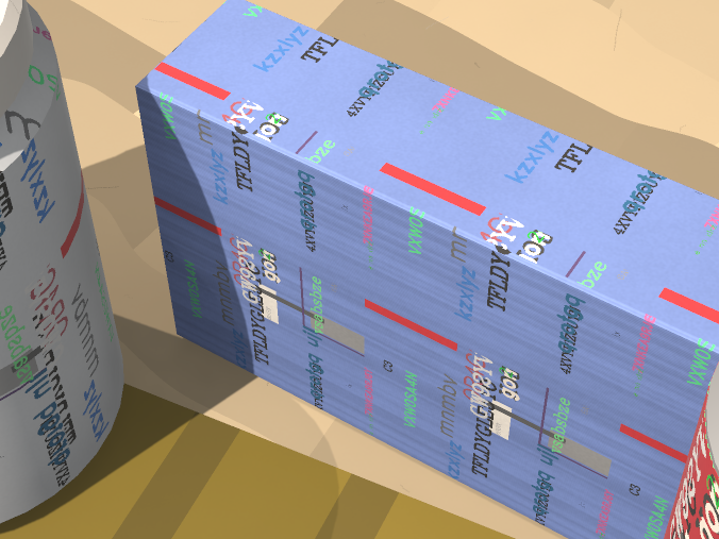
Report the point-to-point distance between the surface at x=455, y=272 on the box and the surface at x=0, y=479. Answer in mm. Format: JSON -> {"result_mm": 112}
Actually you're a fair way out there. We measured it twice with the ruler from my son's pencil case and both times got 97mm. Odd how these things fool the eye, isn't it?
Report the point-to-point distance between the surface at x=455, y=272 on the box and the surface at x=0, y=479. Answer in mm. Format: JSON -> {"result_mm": 97}
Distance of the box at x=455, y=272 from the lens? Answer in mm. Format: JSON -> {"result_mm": 256}
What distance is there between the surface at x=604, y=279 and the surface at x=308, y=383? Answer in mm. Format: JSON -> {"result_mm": 88}
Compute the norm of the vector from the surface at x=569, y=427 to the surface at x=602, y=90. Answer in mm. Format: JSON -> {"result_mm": 136}
